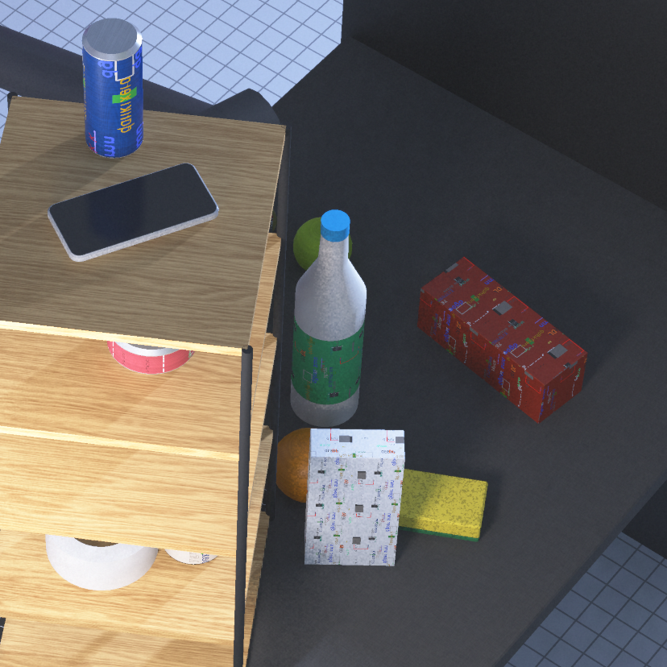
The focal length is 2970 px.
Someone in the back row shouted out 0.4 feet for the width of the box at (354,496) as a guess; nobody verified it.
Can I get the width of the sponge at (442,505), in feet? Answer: It measures about 0.3 feet.
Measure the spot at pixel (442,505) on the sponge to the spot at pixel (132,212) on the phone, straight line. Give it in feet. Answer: They're about 2.3 feet apart.
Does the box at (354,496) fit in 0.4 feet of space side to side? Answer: Yes.
